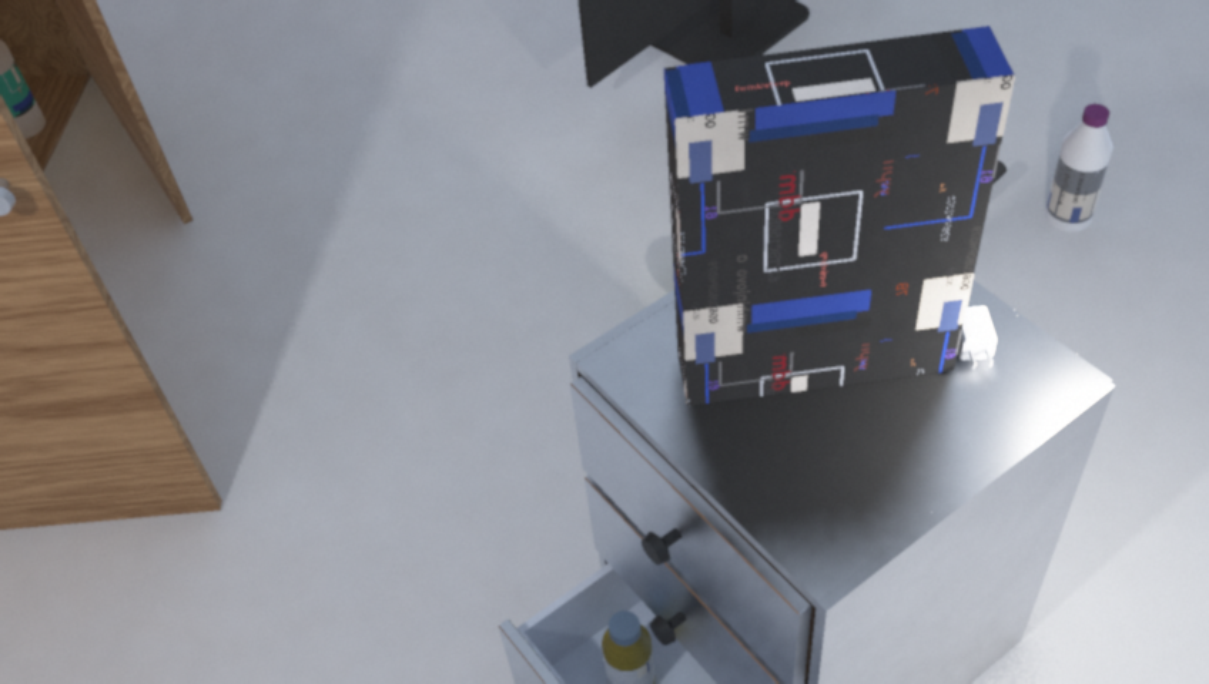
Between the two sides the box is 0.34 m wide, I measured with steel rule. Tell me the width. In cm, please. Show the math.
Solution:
True size: about 34.0 cm (given)
Answer: 34.0 cm
